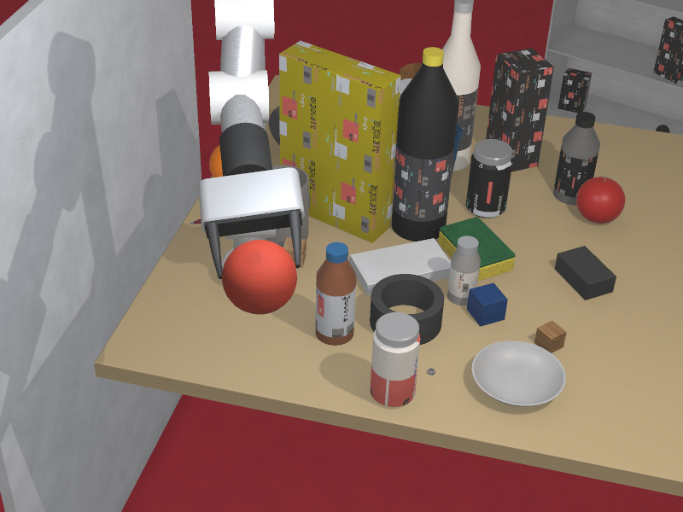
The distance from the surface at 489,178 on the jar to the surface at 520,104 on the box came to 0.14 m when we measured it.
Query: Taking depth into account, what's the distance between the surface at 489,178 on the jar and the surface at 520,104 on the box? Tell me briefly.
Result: You said it's 0.14 m.
